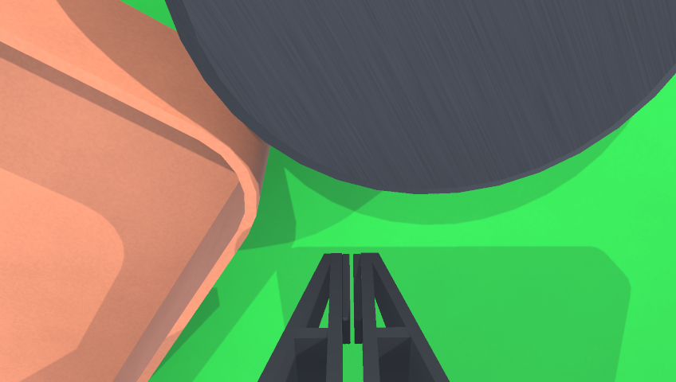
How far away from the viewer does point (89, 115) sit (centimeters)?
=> 13.9 cm
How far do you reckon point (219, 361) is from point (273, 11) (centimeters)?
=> 12.8 cm
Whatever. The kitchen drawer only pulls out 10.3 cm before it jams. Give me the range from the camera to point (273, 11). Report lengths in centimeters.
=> 9.2 cm
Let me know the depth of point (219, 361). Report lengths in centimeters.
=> 19 cm
